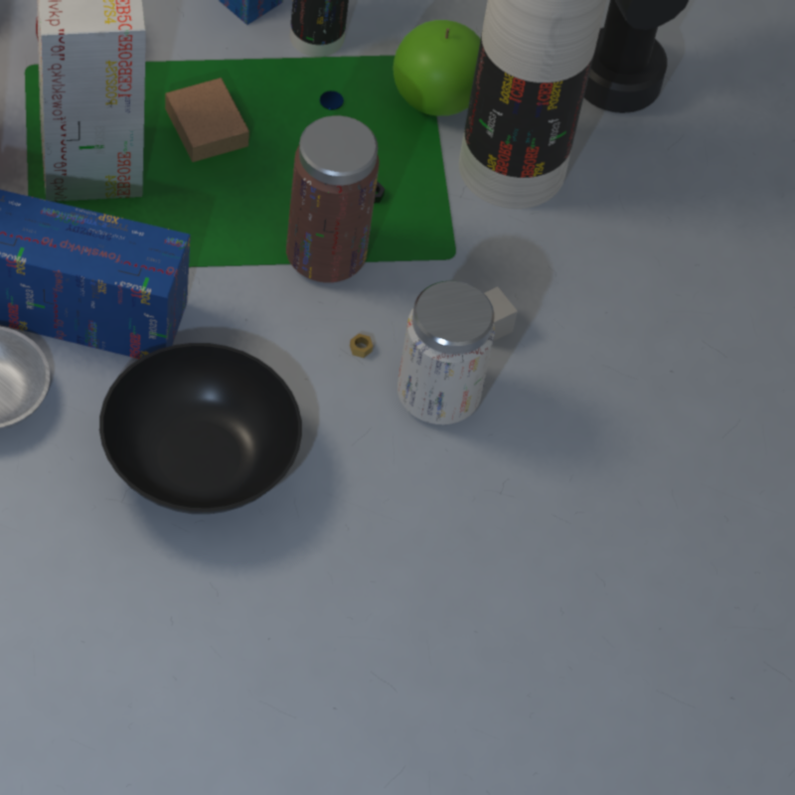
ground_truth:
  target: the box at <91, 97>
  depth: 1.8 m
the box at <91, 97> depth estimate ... 1.8 m.
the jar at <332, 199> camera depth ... 1.77 m.
